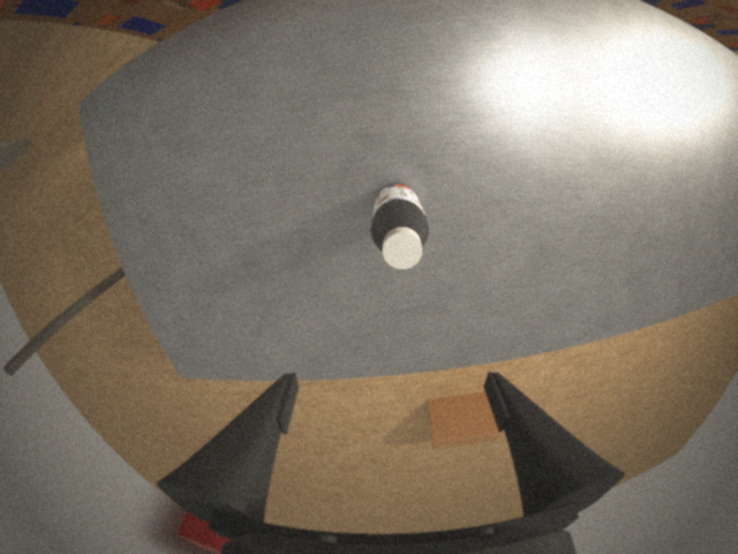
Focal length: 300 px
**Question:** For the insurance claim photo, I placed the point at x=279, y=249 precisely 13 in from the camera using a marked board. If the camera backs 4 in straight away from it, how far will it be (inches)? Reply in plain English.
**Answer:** It works out to 17 in.

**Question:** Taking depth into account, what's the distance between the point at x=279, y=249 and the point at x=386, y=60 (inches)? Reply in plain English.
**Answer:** Taking depth into account, the point at x=279, y=249 and the point at x=386, y=60 are 9.1 in apart.

